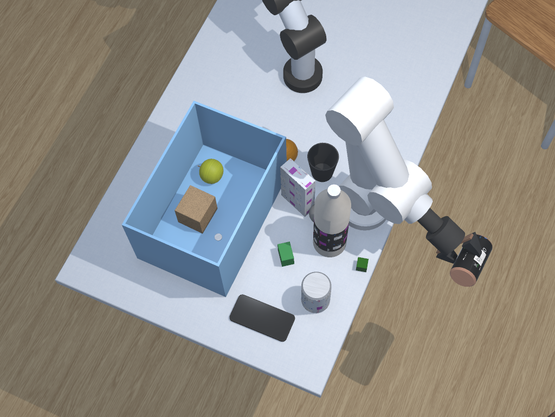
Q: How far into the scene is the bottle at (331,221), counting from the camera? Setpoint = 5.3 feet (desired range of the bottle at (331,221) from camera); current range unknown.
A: 6.7 feet
